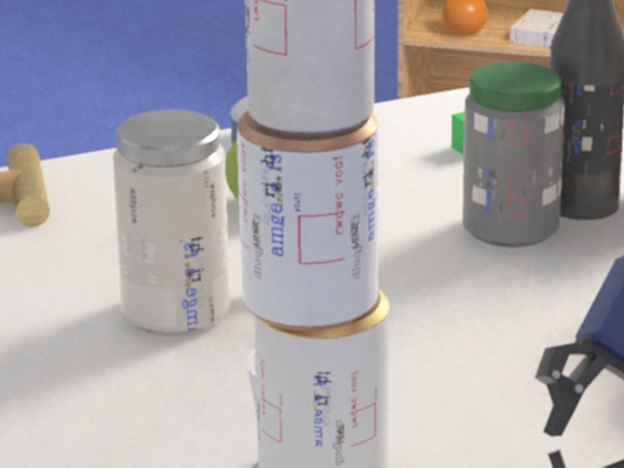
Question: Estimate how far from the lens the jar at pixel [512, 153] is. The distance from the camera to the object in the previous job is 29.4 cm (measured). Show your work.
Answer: Real span: about 14.1 cm
Edges: (511, 246), (514, 62)
Span in the image = sqrt((514 - 511)^2 + (246 - 62)^2) = 184 px
Focal length: about 2080 px
Distance = focal length * real span / span in the image = 2080 * 14.1 / 184 = 159.4 cm
